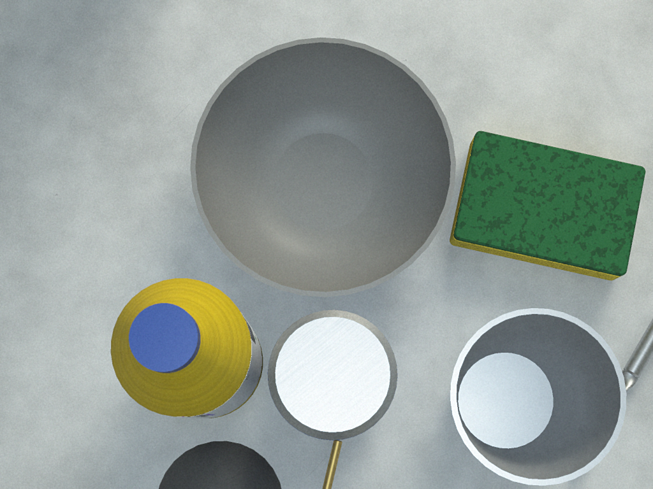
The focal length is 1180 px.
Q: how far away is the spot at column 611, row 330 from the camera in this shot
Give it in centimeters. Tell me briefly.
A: 72 cm.
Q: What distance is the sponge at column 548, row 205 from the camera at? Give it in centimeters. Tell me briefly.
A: 71 cm.
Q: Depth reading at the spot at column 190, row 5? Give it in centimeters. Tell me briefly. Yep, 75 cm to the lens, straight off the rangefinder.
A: Based on your figure, 75 cm.
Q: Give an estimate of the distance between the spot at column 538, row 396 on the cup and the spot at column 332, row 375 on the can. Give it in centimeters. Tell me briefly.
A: 17 cm
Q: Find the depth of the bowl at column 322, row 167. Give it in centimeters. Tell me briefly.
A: Depth: 73 cm.
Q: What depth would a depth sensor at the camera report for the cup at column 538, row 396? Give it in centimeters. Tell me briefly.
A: Depth: 71 cm.
